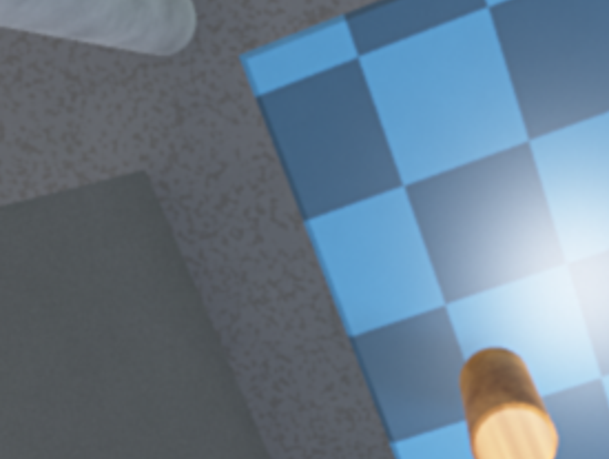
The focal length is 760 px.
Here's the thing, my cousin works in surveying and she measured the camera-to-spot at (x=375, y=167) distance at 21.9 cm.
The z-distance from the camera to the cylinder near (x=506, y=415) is 17.8 cm.
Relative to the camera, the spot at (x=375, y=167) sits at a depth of 21.9 cm.
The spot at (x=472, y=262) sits 21.9 cm from the camera.
